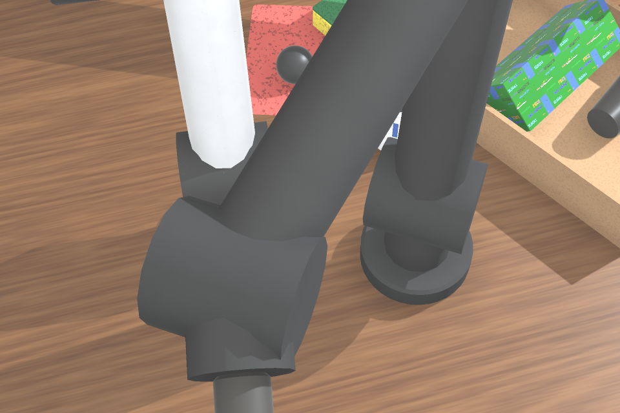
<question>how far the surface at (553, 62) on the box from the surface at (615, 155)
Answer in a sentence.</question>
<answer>The segment joining the surface at (553, 62) on the box and the surface at (615, 155) has a length of 14.9 cm.</answer>
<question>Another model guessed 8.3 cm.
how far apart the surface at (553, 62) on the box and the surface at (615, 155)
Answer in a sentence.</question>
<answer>The distance from the surface at (553, 62) on the box to the surface at (615, 155) is 14.9 cm.</answer>
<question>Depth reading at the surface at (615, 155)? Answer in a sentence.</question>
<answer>The distance between the lens and the surface at (615, 155) is 119 cm.</answer>
